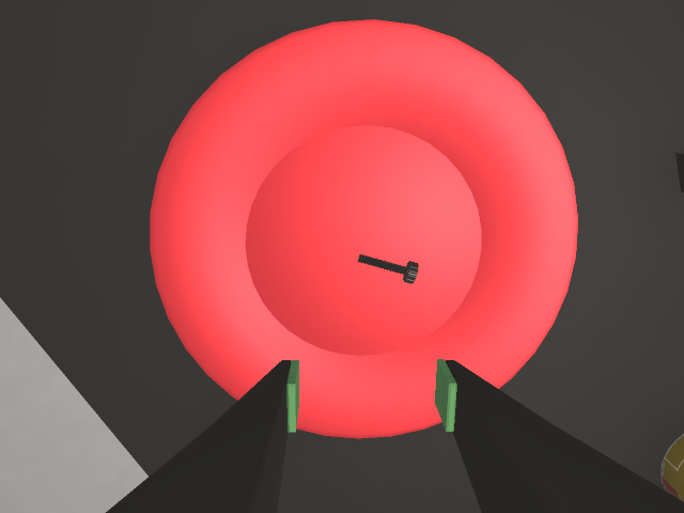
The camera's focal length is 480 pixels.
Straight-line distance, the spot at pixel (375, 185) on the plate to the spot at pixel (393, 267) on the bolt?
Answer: ~5.4 cm
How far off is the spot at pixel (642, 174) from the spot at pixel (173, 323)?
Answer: ~32 cm
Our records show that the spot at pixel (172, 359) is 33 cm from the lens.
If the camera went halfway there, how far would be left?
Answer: 16.5 cm
